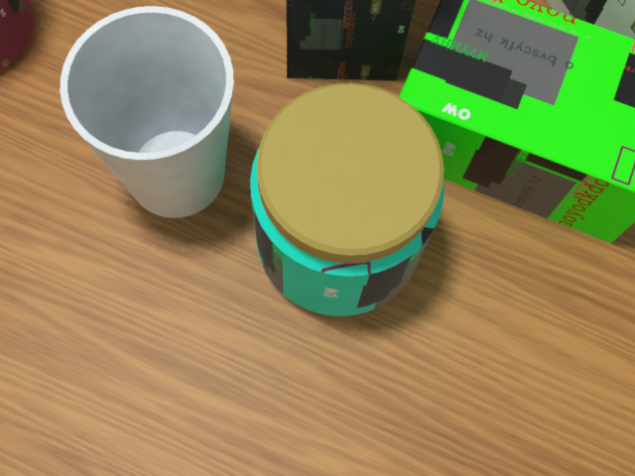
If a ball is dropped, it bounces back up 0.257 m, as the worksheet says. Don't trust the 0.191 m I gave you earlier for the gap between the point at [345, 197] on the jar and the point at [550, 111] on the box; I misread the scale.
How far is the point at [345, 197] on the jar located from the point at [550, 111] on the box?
About 0.118 m, straight-line.
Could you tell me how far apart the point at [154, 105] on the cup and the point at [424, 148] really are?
About 0.15 m, straight-line.
